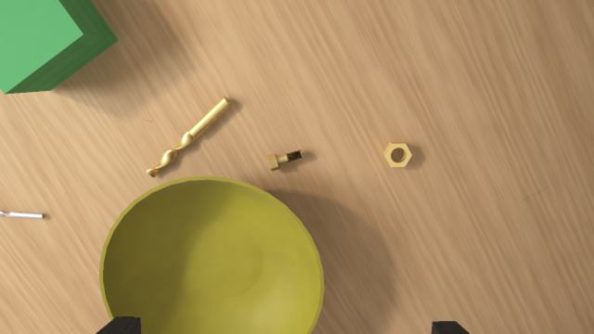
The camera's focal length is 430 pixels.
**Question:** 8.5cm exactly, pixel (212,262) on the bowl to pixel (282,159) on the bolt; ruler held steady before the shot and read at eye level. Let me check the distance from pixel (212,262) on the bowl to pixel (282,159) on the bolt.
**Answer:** 8.5cm

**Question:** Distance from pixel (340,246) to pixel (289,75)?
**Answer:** 11.4cm

